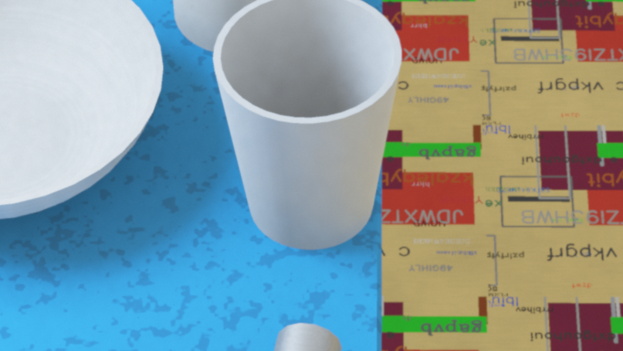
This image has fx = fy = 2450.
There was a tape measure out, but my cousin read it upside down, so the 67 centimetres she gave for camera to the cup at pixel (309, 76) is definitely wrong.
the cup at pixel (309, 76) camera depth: 104.5 centimetres
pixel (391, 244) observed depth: 185.3 centimetres
